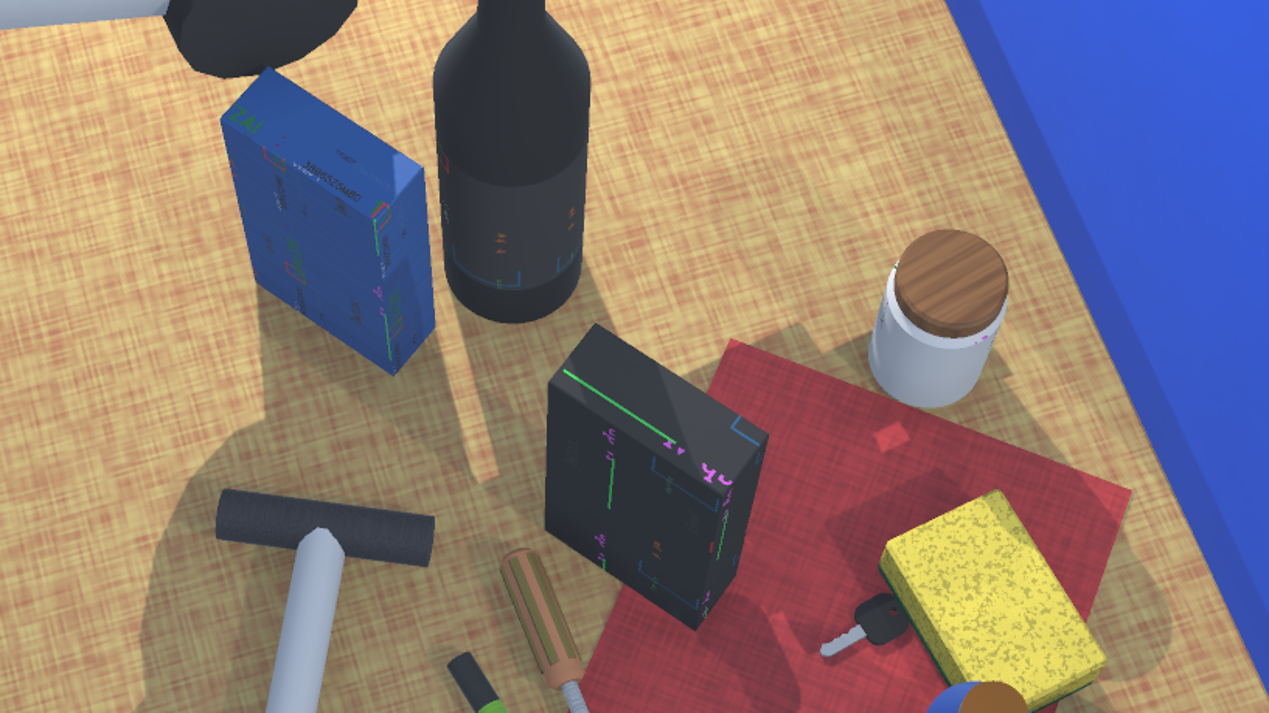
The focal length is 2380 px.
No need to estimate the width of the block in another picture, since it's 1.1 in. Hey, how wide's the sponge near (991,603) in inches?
Around 2.9 in.

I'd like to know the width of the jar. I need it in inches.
Around 2.3 in.

